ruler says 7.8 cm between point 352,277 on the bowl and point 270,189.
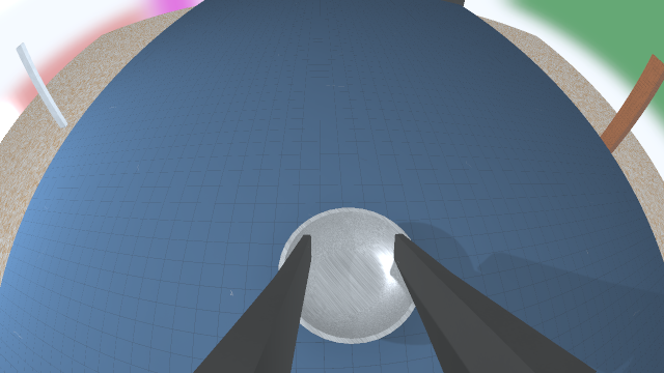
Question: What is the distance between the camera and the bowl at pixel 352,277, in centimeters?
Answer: 13.3 cm.

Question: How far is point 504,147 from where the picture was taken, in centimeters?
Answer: 20.6 cm.

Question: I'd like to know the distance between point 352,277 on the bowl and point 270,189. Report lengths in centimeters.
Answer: 7.8 cm.

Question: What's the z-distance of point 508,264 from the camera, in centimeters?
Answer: 14 cm.

